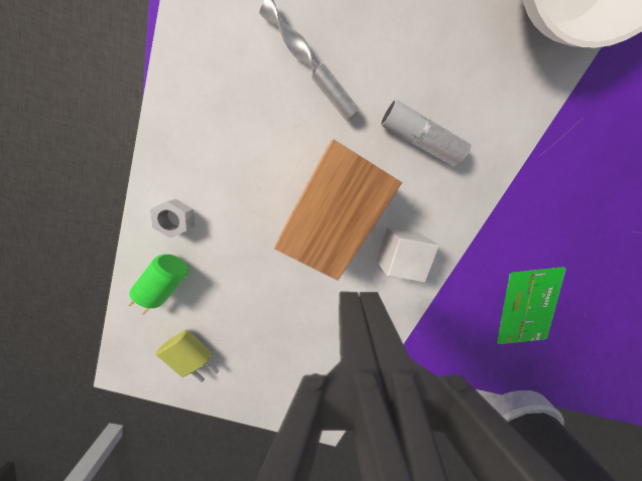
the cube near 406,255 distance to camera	0.173 metres
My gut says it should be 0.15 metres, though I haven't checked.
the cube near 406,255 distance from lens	0.173 metres
